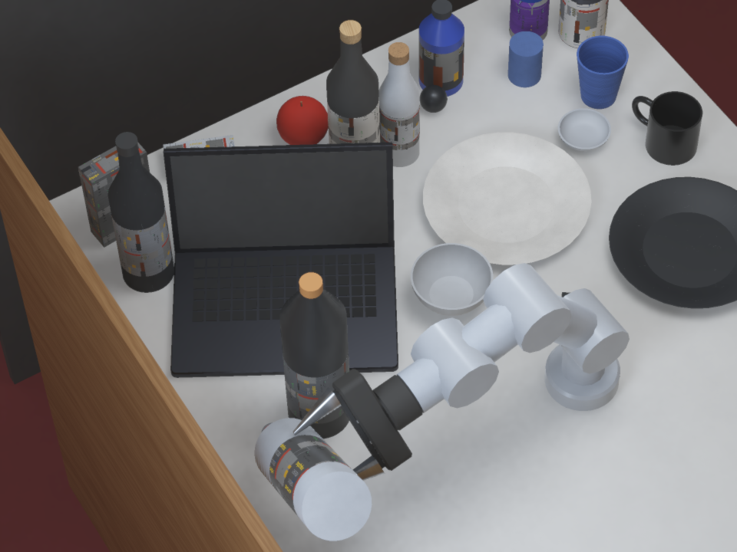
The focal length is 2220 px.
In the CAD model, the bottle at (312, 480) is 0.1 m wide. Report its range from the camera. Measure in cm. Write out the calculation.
True size: about 10.0 cm (as stated)
Opposite edges: (285, 501), (337, 454)
Apparent size = sqrt((337 - 285)^2 + (501 - 454)^2) = 70 px
Depth = focal length * true size / apparent size = 2220 * 10.0 / 70 = 317.1 cm
